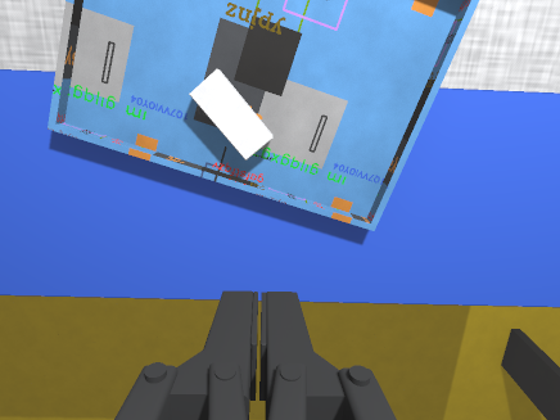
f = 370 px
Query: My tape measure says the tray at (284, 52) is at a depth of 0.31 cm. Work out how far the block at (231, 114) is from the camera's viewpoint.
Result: ~0.301 metres
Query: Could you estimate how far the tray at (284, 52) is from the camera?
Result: 0.31 cm can't be right. It looks like about 0.307 metres.
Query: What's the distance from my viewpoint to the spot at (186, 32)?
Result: ~0.299 metres
